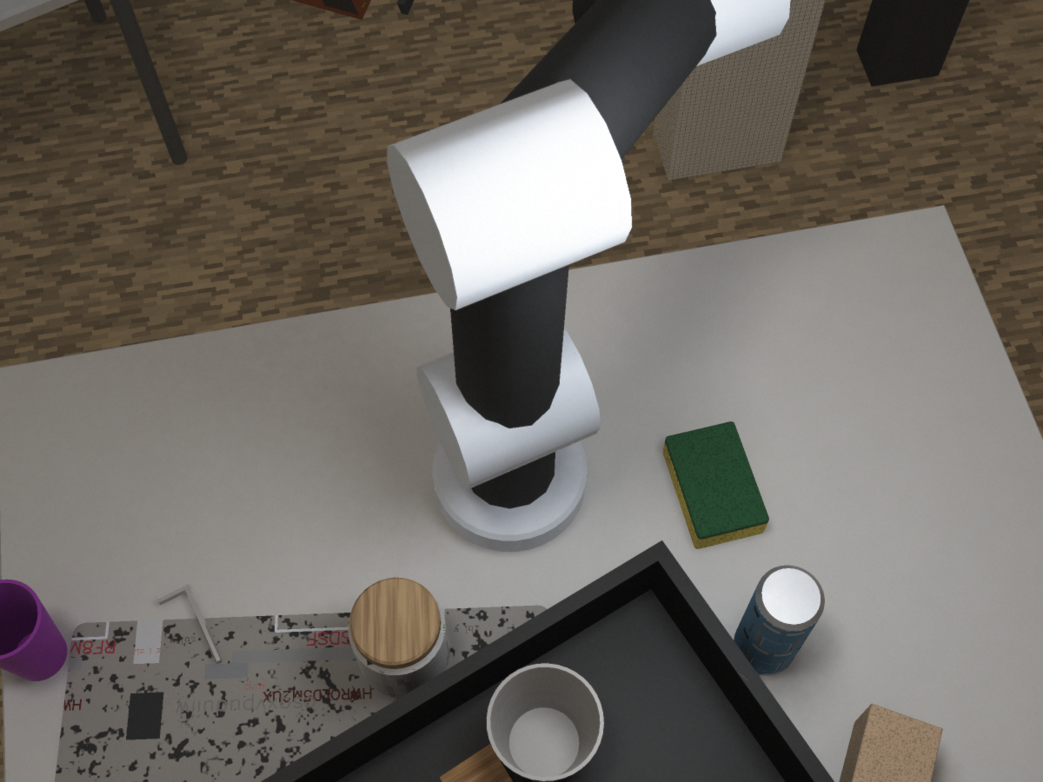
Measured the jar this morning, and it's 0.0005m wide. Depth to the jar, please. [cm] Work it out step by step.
0.0005m can't be right, so I'll go by the picture.
Physical size ~ 7.6 cm
Opposite edges: (355, 656), (442, 612)
Size in pixels = sqrt((442 - 355)**2 + (656 - 612)**2) = 97 px
Focal length ~ 1330 px
Distance from the camera = focal length * physical size / size in pixels = 1330 * 7.6 / 97 = 104.2 cm
